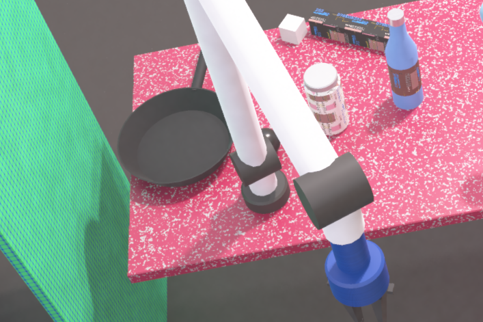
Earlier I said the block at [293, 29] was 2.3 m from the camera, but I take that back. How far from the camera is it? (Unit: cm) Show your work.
Actual span ≈ 5.9 cm
Edges: (279, 25), (306, 33)
Span in the image = sqrt((306 - 279)^2 + (33 - 25)^2) = 28 px
Focal length ≈ 1000 px
Distance from the camera = focal length * actual span / span in the image = 1000 * 5.9 / 28 = 210.7 cm
